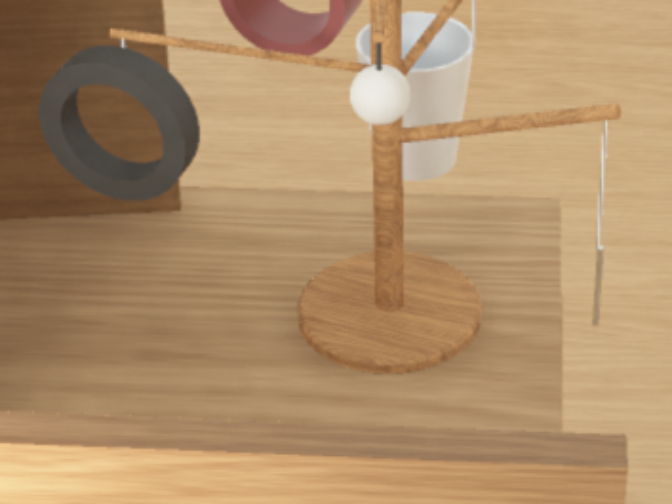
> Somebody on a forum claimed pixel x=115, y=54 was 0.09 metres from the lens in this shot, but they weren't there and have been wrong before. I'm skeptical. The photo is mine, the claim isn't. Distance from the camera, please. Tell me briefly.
1.27 metres or so.
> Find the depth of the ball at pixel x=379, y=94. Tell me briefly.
The ball at pixel x=379, y=94 sits about 1.23 metres away.
